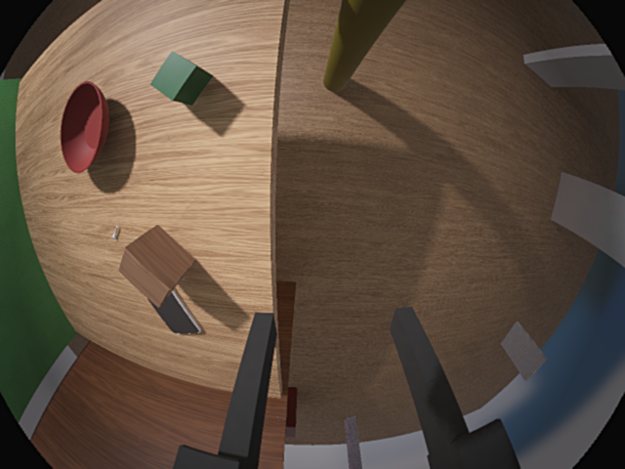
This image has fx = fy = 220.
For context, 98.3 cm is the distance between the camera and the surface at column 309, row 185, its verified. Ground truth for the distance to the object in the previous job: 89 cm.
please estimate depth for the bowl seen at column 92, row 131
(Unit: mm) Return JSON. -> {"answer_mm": 199}
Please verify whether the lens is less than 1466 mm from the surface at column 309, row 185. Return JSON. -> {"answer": true}
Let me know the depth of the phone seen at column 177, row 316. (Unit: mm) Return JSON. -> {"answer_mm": 339}
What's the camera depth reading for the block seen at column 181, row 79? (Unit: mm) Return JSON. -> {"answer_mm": 160}
